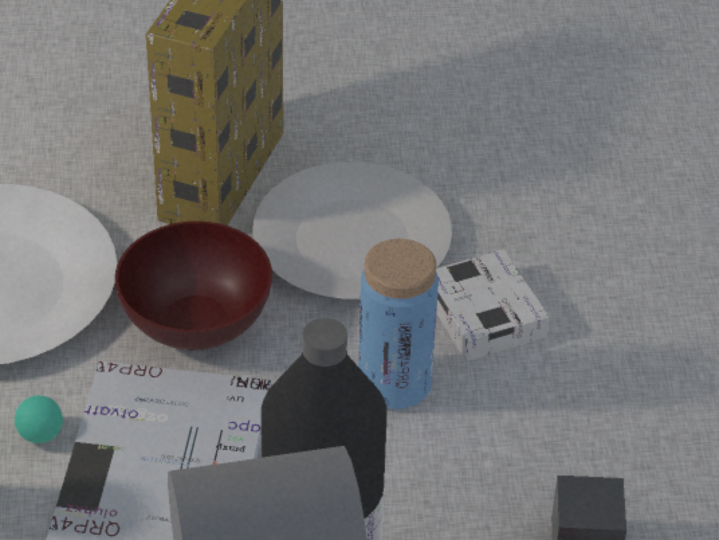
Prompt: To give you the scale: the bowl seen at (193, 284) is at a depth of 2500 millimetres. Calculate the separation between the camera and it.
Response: 2500 millimetres.

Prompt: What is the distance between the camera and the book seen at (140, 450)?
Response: About 2309 millimetres.

